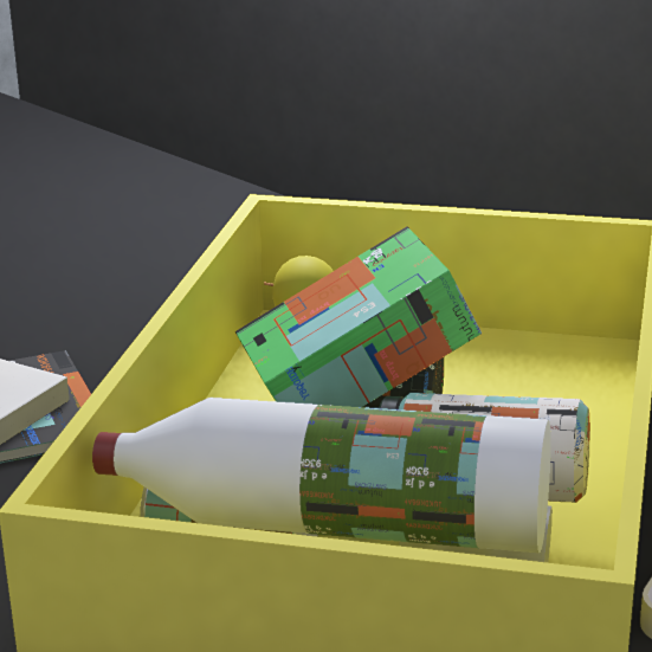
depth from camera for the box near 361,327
Approximately 116 cm.
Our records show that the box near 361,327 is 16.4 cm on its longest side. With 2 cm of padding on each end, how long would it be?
20.4 cm.
